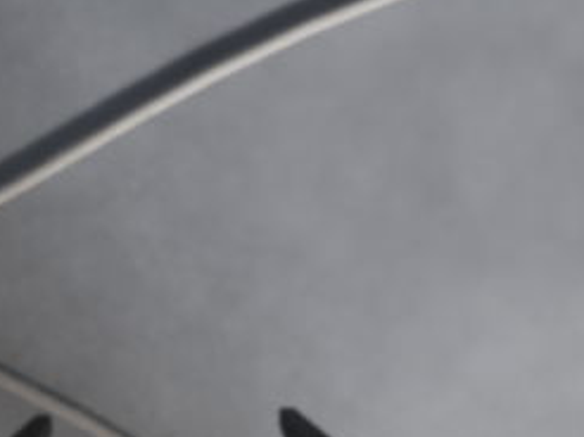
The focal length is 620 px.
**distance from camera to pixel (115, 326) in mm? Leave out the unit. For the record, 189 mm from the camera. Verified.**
189

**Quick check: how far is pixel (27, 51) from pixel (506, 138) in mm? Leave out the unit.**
151

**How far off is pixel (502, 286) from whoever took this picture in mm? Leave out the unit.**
216

